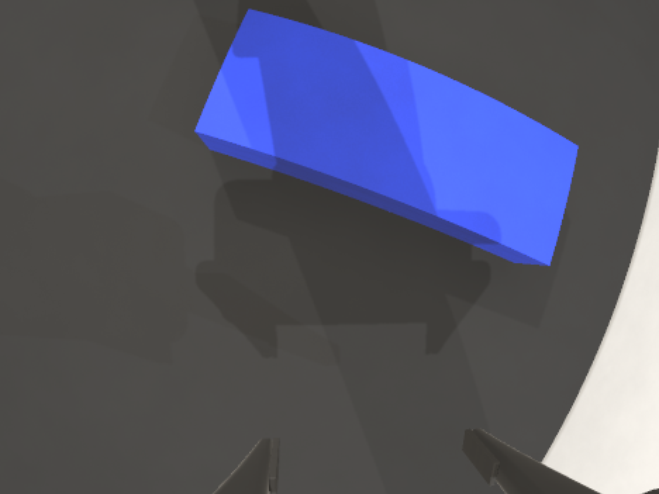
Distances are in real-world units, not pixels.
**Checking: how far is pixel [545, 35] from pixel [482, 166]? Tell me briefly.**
Roughly 4.7 in.

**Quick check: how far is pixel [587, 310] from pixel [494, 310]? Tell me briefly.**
Looks like 2.5 in.

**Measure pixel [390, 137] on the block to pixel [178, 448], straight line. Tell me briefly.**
Just about 7.1 in.

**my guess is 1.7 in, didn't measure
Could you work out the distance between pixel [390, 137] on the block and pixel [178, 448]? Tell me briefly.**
Straight line: 7.1 in.

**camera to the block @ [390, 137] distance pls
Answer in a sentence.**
The block @ [390, 137] sits about 6.4 in away.

